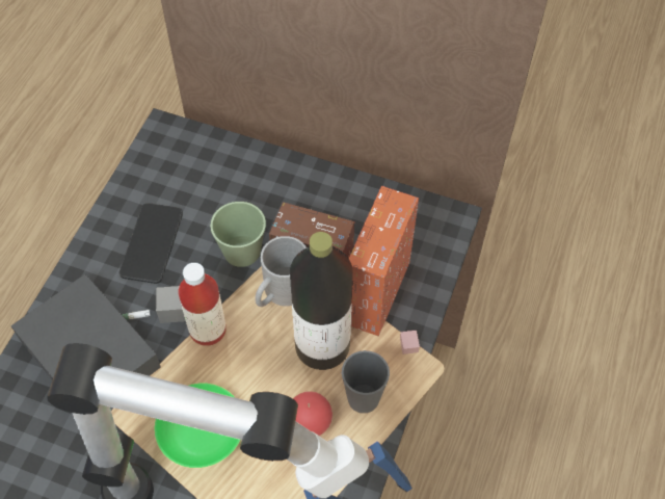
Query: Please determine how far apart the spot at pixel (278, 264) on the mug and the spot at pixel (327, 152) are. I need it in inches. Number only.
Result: 15.2
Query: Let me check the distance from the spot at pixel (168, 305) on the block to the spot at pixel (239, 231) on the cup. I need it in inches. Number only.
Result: 7.4
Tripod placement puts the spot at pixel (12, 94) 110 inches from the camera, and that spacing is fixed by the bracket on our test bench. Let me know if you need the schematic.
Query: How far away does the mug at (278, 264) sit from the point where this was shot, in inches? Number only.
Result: 61.1
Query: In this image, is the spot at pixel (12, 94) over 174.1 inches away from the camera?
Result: nope
